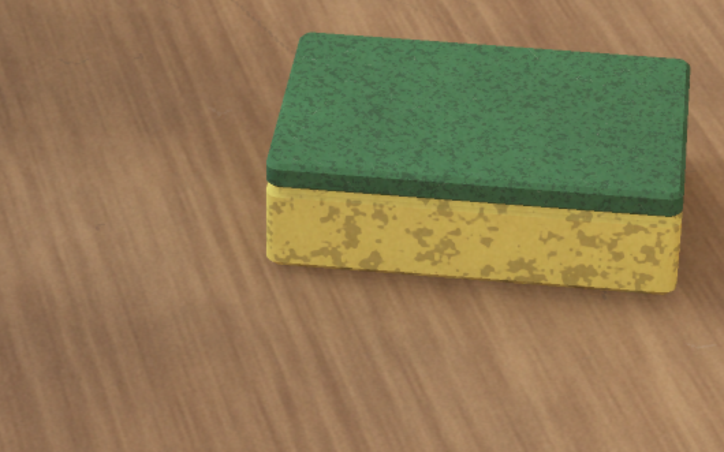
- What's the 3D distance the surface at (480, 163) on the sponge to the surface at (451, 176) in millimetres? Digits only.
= 8
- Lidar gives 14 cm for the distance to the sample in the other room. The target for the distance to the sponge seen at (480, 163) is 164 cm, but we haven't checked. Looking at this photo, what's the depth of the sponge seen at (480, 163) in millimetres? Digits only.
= 637
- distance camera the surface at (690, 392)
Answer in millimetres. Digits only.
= 615
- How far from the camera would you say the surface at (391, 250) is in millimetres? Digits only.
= 643
